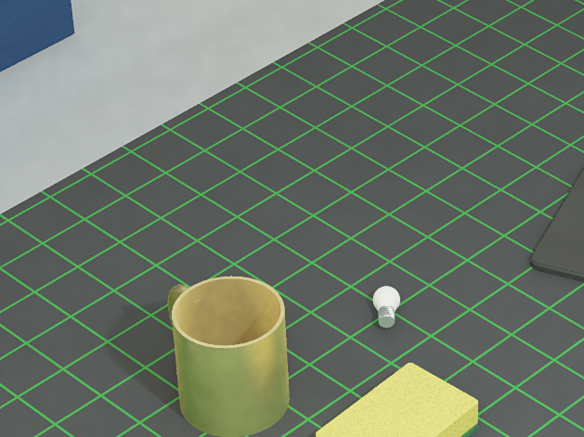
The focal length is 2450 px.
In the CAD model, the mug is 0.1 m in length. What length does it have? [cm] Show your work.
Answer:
Actual size = 10.0 cm (from the question)
No estimate is needed, so the answer is 10.0 cm.
